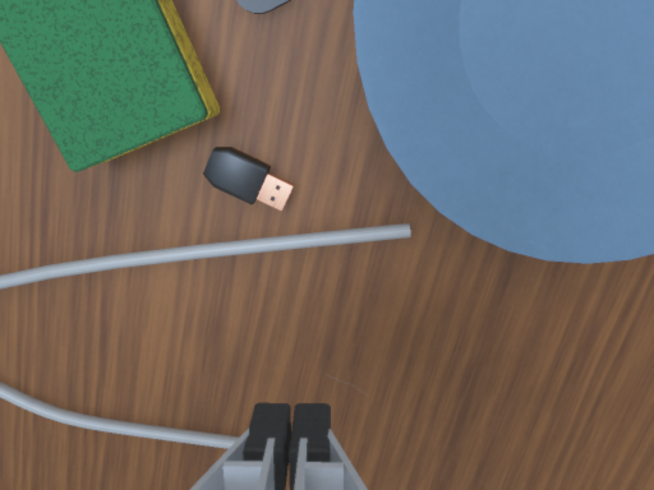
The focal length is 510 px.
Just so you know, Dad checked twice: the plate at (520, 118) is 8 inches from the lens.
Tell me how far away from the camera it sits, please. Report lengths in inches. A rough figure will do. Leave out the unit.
8
